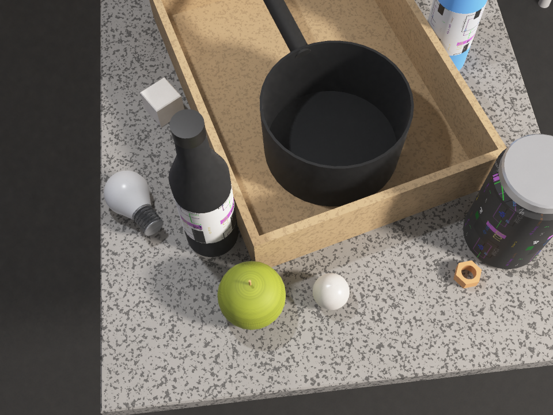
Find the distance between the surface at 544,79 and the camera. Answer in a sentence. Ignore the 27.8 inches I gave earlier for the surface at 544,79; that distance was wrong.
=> The z-distance from the camera to the surface at 544,79 is 66.7 inches.
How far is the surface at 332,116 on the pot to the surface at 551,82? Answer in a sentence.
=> The surface at 332,116 on the pot and the surface at 551,82 are 40.9 inches apart.
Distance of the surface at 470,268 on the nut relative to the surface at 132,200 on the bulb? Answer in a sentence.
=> As the crow flies, the surface at 132,200 on the bulb to the surface at 470,268 on the nut is 15.1 inches.
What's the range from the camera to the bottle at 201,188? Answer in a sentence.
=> Along the camera's viewing axis, the bottle at 201,188 is 25.8 inches out.
